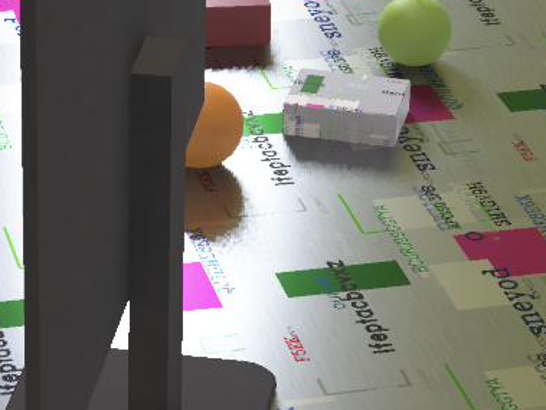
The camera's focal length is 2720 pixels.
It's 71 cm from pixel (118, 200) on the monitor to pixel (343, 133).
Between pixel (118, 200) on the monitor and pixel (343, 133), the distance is 71 cm.
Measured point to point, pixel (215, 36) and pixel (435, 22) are 24 cm apart.
